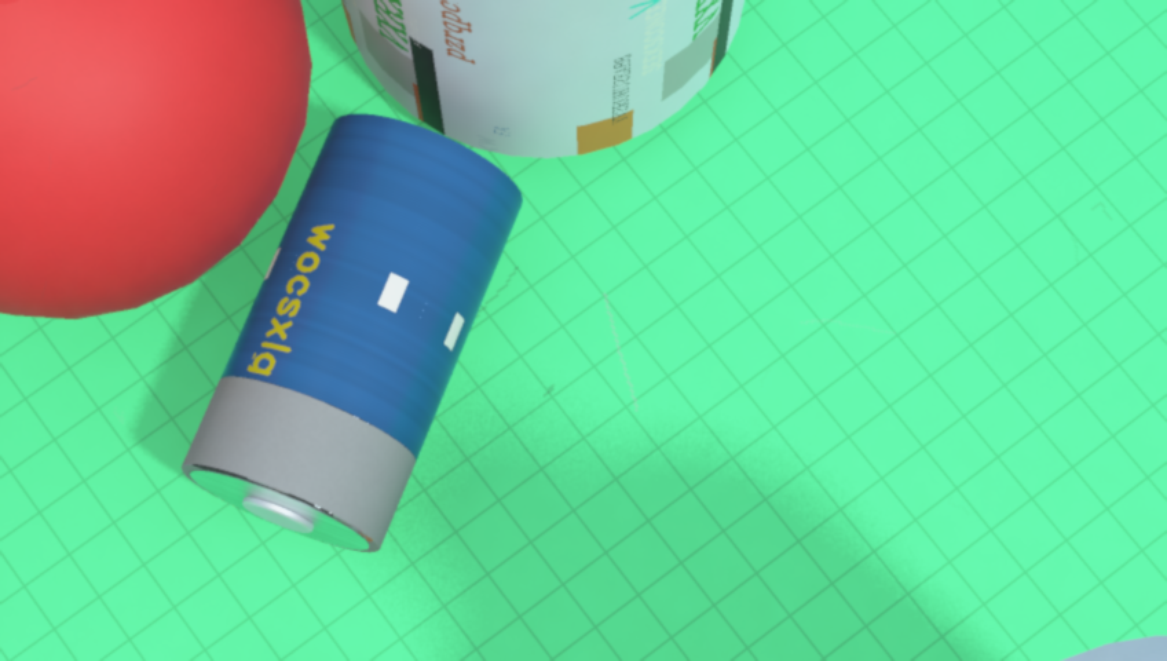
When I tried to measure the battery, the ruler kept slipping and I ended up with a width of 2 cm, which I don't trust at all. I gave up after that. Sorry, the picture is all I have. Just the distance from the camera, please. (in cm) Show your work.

Physical span ≈ 3.2 cm
Endpoints: (260, 288), (453, 370)
Span in pixels = √((453 − 260)² + (370 − 288)²) = 210 px
Focal length ≈ 2480 px
Depth = focal length × physical span ÷ span in pixels = 2480 × 3.2 ÷ 210 = 37.8 cm
